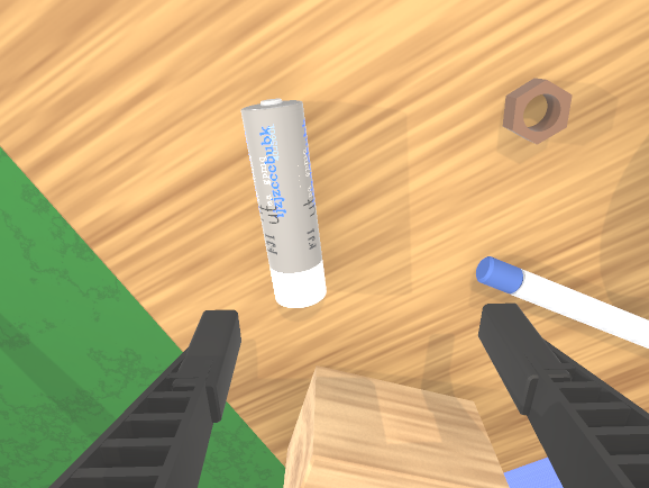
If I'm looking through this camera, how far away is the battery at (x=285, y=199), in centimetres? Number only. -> 12.8
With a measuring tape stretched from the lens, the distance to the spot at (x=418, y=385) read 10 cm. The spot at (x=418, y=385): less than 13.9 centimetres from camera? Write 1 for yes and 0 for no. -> 1
